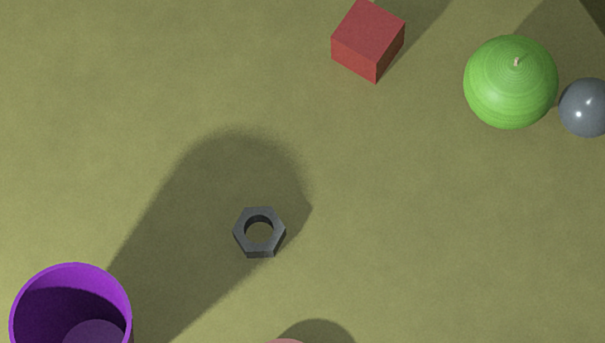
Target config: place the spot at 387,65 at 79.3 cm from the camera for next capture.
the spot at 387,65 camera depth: 107.3 cm
